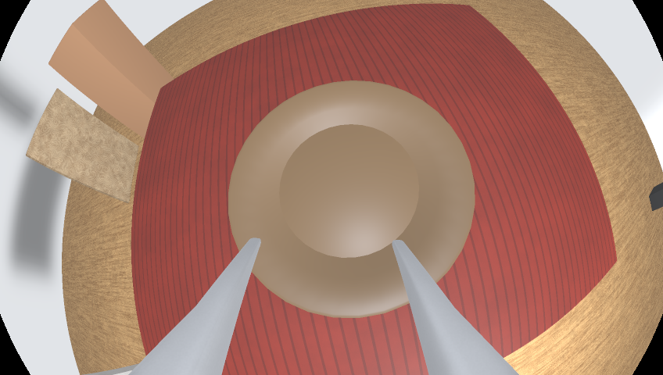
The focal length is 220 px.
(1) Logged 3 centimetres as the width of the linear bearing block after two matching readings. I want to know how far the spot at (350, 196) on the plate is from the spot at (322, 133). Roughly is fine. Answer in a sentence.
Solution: The distance is about 8 centimetres.
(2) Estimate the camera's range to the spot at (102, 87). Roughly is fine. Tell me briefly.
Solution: 75 centimetres from the camera.
